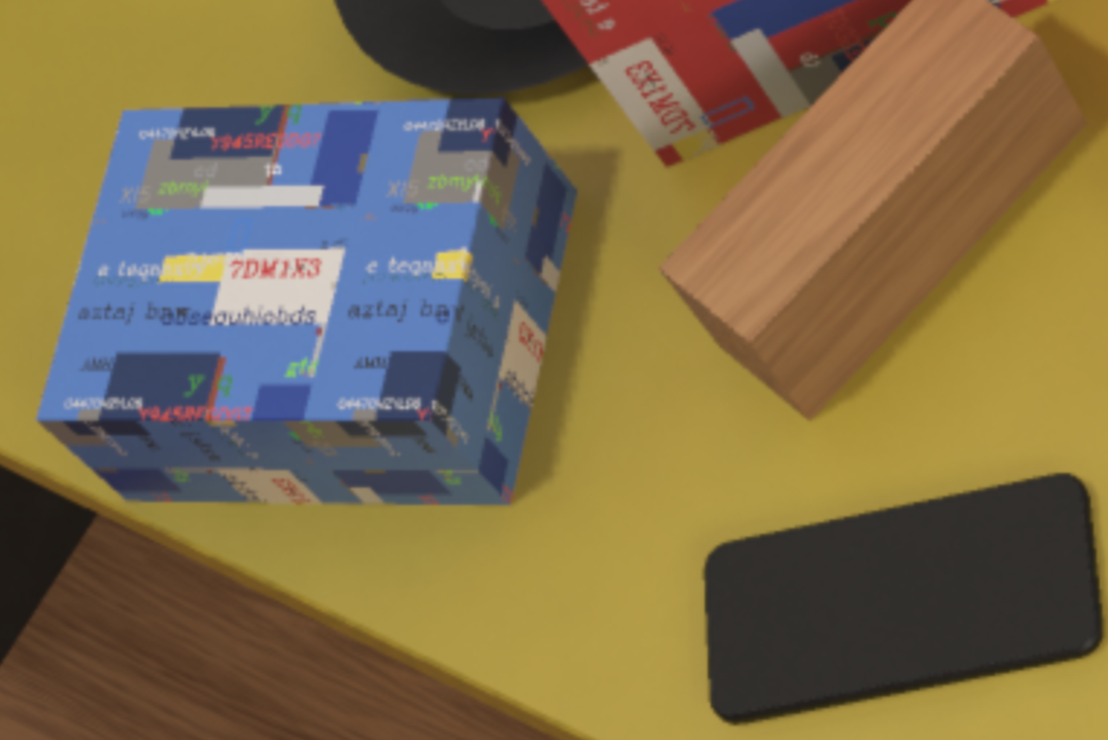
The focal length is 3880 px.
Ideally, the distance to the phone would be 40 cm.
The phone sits 147 cm from the camera.
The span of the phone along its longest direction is 15 cm.
